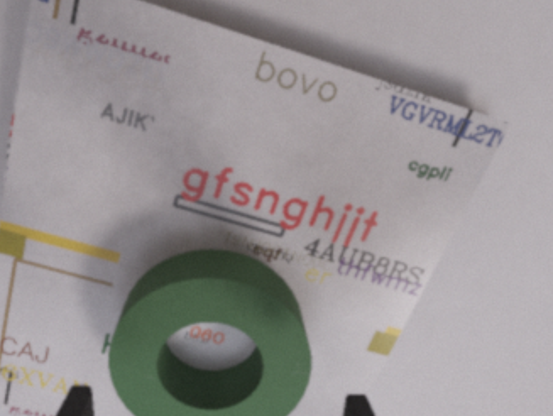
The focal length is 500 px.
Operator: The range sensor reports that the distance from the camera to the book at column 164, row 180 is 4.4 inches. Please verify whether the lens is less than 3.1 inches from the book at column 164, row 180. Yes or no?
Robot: no
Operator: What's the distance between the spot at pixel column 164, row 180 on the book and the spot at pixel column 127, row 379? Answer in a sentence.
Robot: In the real scene, the spot at pixel column 164, row 180 on the book and the spot at pixel column 127, row 379 are separated by 1.9 inches, point to point.
